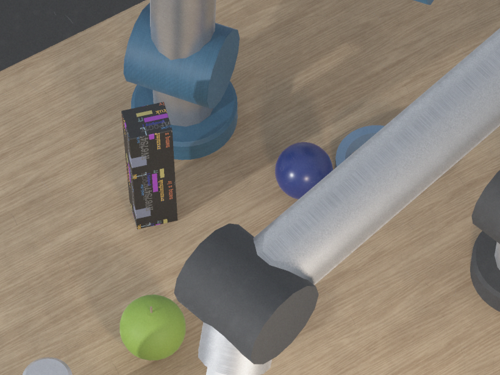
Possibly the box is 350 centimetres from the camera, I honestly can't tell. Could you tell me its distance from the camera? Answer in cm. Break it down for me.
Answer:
Physical span ≈ 5.3 cm
Opposite edges: (126, 167), (173, 163)
Span in pixels = √((173 - 126)² + (167 - 163)²) = 47 px
Focal length ≈ 2180 px
Distance = focal length · physical span / span in pixels = 2180 · 5.3 / 47 = 245.8 cm
